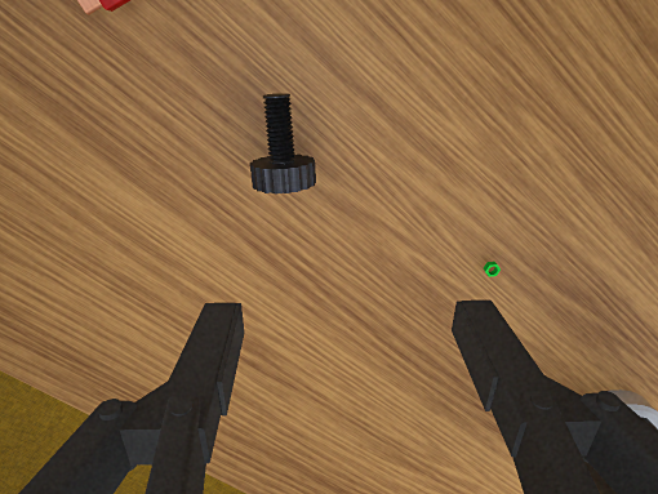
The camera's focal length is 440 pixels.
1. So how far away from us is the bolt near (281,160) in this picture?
Roughly 255 millimeters from the viewpoint.
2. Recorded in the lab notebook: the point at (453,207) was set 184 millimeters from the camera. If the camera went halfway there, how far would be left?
Going by the figure you gave, it's 92 millimeters.
